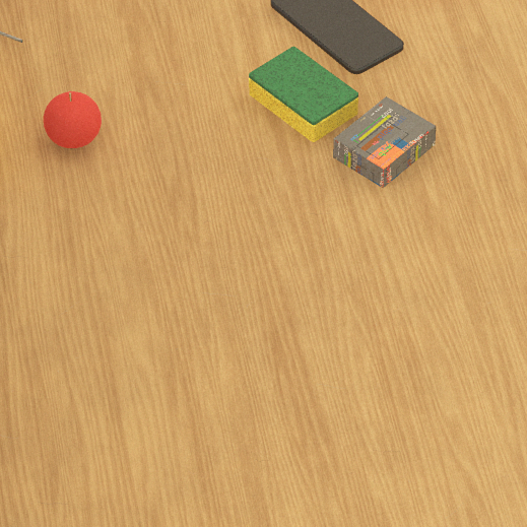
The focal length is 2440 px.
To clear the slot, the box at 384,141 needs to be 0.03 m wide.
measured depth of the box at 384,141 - 2.52 m
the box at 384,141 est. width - 0.09 m
